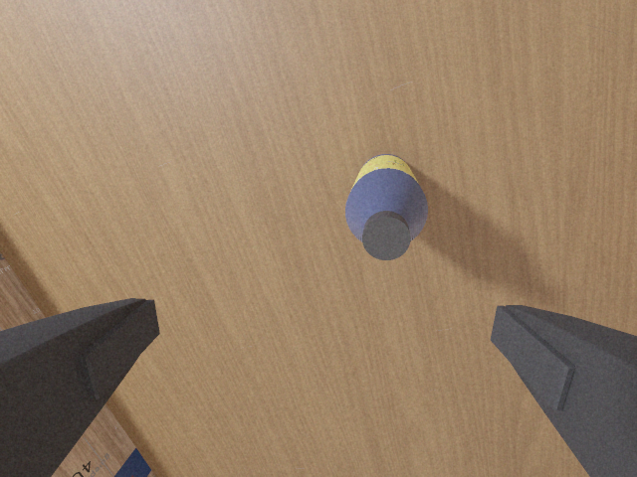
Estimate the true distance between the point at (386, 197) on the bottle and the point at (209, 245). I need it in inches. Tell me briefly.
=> 13 inches or so.
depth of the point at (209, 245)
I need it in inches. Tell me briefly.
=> 17.6 inches from the camera.
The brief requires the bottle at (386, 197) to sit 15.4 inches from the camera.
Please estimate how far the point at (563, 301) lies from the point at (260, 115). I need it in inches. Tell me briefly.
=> The distance is about 17.8 inches.
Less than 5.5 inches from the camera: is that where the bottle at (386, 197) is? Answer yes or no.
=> No.
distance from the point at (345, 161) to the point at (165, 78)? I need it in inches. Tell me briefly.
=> About 9.9 inches apart.
